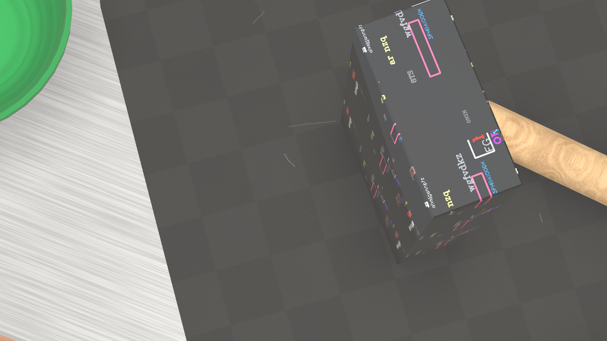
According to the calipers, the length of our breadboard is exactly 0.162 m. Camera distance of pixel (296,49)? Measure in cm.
64.8 cm.
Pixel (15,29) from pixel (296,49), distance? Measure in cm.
15.8 cm.
